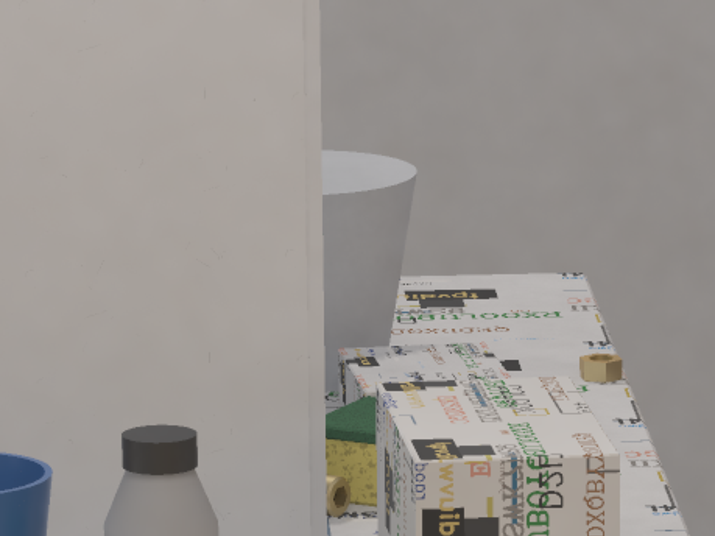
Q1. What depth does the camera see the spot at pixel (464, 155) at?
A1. 4.6 meters.

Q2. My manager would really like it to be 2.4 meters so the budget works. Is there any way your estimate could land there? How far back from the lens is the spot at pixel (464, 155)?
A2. 4.6 meters.

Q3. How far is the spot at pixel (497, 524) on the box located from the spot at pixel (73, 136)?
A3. 0.25 meters.

